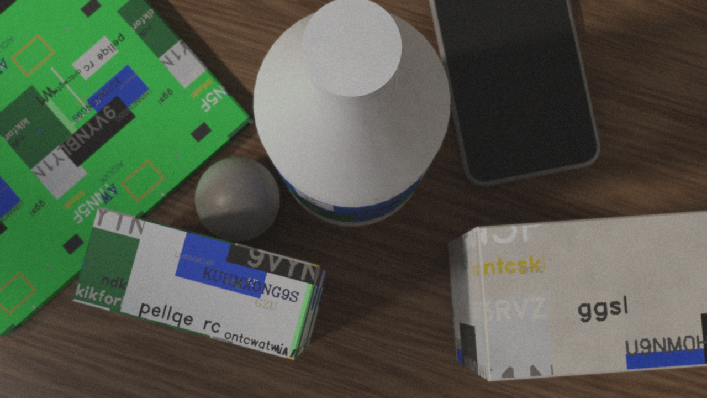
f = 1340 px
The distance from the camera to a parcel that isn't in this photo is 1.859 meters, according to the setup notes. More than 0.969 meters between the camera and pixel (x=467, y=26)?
Nope.
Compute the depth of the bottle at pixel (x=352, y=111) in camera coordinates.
About 0.432 meters.
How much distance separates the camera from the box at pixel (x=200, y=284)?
About 0.519 meters.
